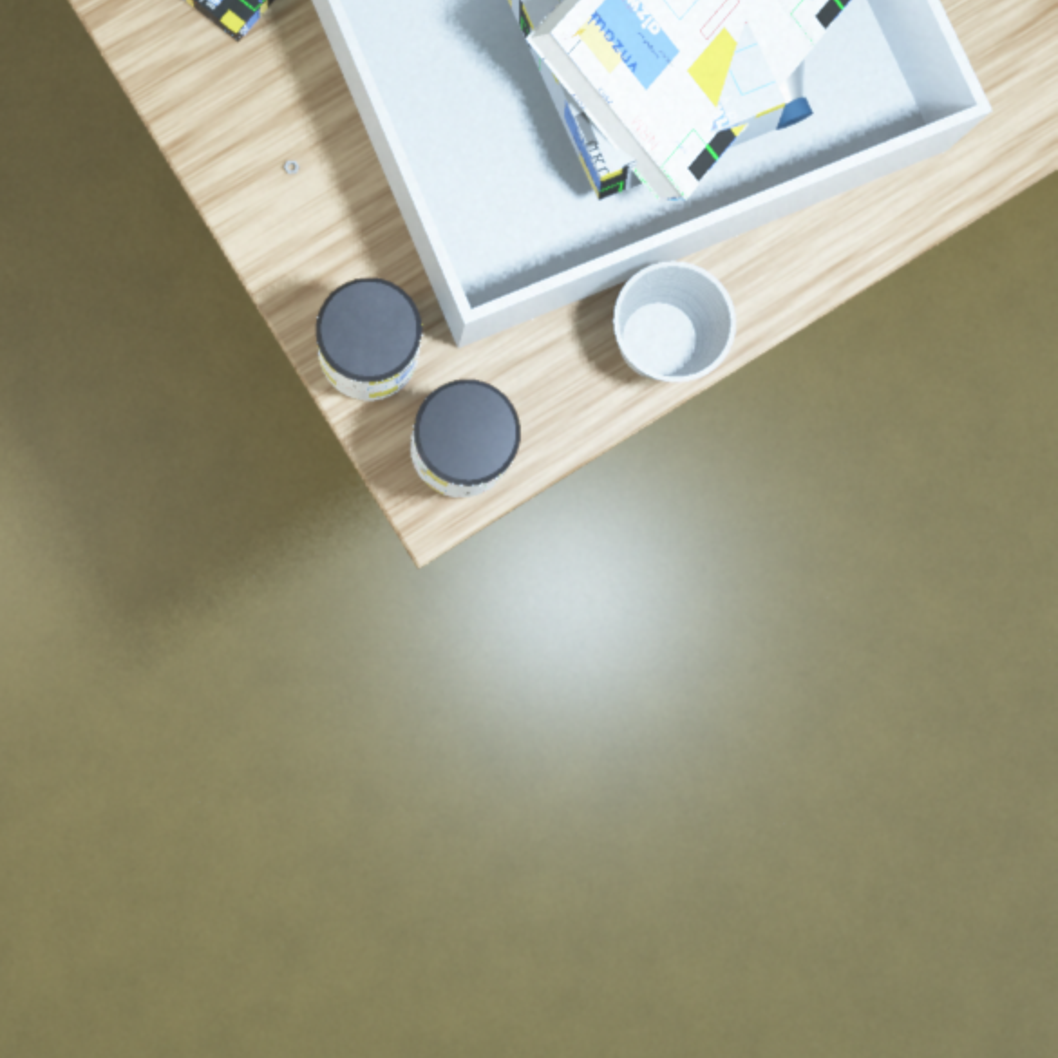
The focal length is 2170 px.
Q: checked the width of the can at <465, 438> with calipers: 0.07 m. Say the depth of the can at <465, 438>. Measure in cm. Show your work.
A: True size ≈ 7.0 cm (from the question)
Opposite edges: (414, 421), (515, 455)
Size in pixels = √((515 − 414)² + (455 − 421)²) = 107 px
Distance = focal length × true size ÷ size in pixels = 2170 × 7.0 ÷ 107 = 142.0 cm
